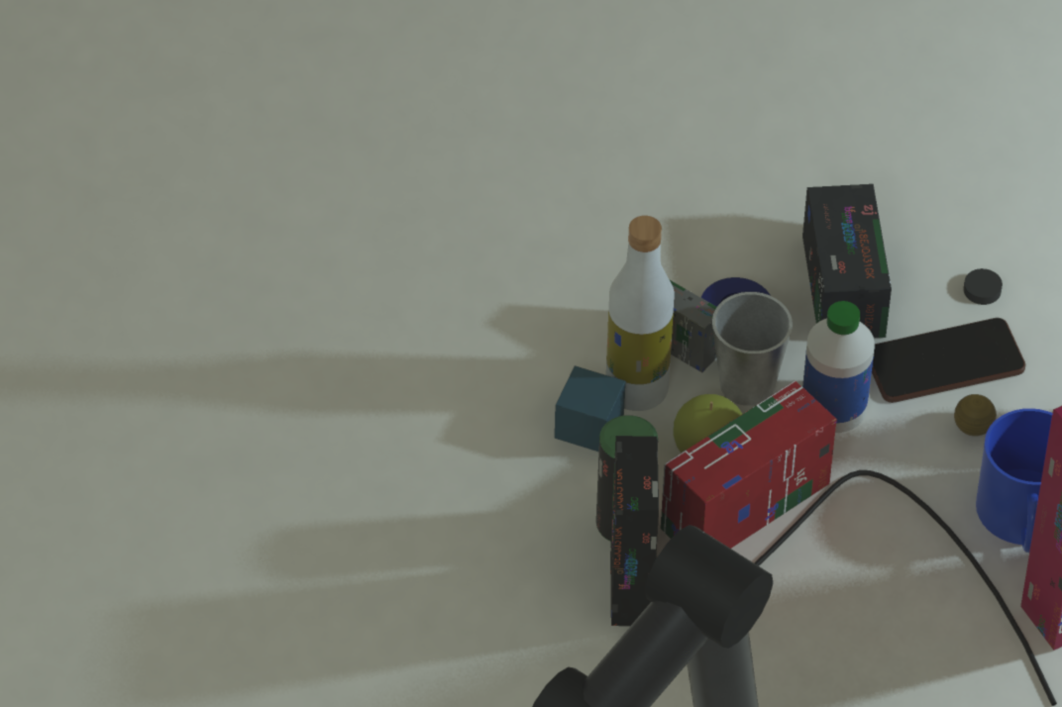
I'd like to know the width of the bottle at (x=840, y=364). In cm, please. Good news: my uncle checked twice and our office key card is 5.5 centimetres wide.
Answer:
6
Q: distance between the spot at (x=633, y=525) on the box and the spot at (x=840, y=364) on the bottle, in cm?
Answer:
31
